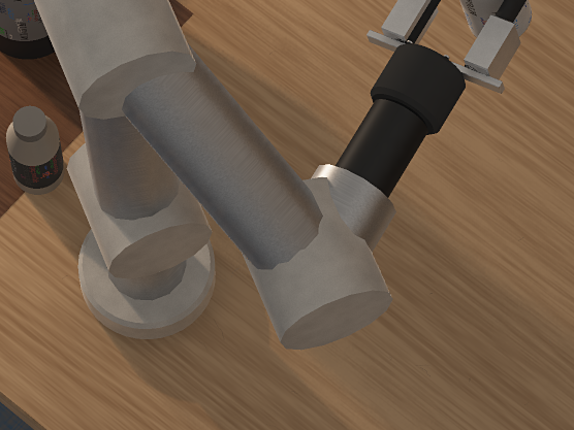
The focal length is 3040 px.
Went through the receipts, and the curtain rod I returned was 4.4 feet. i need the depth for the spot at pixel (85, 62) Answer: About 7.3 feet.
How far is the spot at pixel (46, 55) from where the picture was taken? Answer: Somewhere near 9.4 feet.
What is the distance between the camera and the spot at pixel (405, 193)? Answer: About 9.2 feet from the camera.
